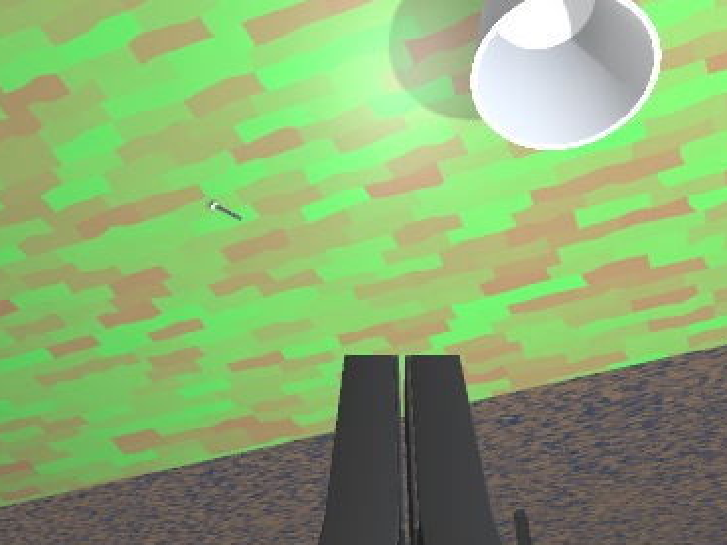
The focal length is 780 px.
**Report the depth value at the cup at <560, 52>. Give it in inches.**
17.5 inches

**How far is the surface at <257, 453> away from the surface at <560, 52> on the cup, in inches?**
84.9 inches

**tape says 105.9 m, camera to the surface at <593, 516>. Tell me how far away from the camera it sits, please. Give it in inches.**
Roughly 105.9 inches. The 105.9 m figure must have the wrong number or unit.

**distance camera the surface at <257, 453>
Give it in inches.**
96.1 inches

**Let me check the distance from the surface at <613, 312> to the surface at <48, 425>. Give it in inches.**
20.7 inches

